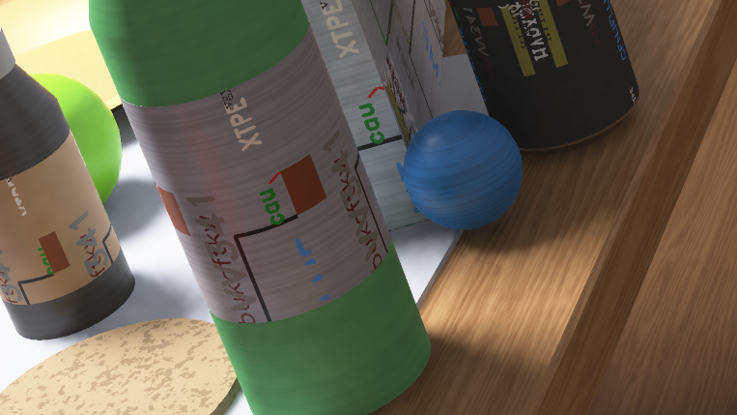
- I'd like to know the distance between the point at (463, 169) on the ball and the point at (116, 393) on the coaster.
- Straight line: 0.134m.
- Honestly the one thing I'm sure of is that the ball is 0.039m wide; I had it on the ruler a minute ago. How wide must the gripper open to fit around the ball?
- 0.039m wide.
